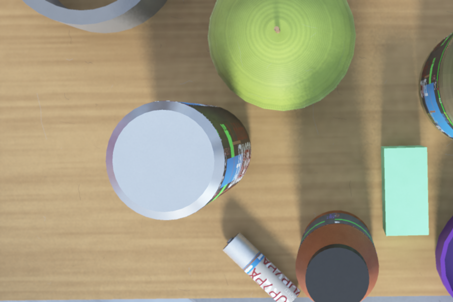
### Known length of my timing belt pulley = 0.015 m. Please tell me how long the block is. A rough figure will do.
The true length of the block, not its pixel size, is 0.05 m.

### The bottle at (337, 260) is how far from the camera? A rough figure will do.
The bottle at (337, 260) has a depth from the camera of 0.42 m.

